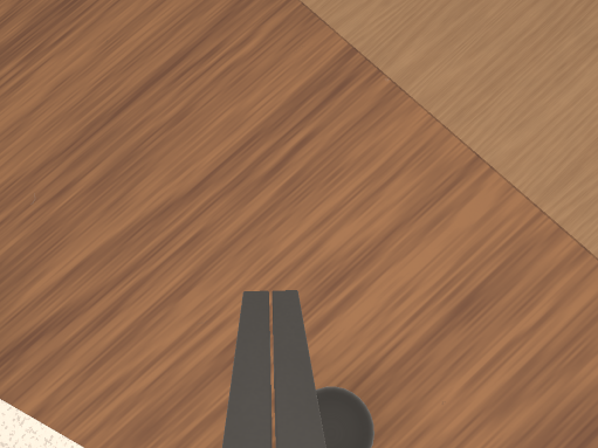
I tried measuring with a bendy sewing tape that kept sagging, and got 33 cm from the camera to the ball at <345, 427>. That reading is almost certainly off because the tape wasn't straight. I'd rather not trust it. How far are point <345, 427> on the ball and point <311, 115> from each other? 18.2 cm
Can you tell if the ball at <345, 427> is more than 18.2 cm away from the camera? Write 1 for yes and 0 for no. 1
